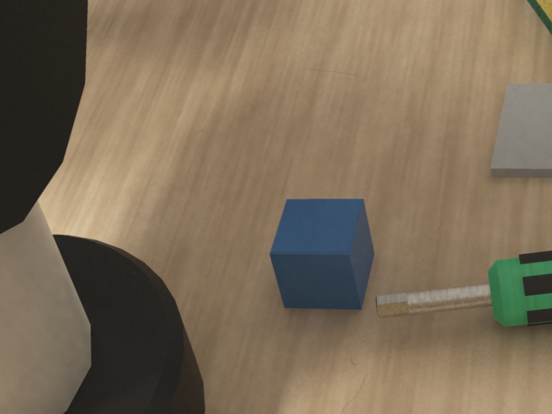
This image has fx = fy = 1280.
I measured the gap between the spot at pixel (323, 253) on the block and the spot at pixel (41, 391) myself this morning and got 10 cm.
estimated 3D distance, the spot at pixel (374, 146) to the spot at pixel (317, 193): 3 cm
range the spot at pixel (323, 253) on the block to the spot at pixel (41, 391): 10 cm
